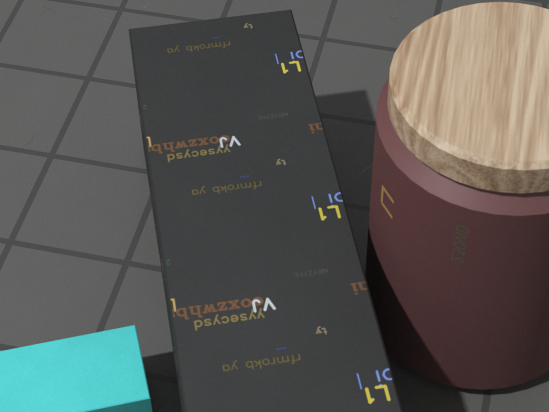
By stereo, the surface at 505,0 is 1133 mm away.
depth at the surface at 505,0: 1133 mm.
